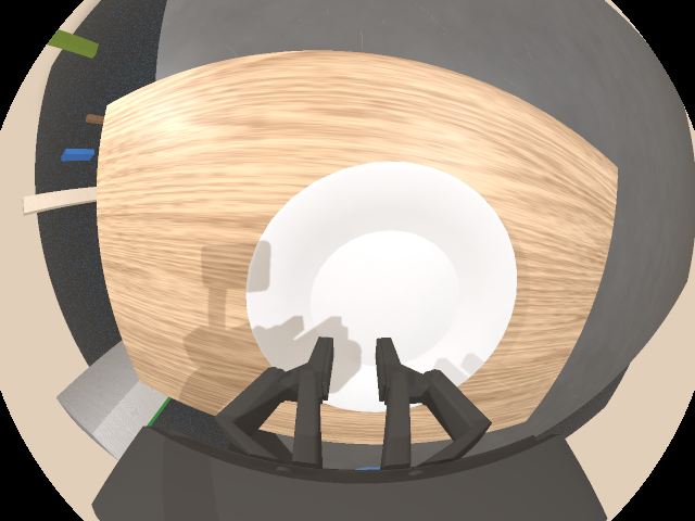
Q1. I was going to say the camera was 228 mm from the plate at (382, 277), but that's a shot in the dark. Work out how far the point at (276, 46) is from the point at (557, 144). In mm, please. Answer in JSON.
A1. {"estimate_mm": 267}

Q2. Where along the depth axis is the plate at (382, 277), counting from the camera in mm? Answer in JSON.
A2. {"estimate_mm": 169}

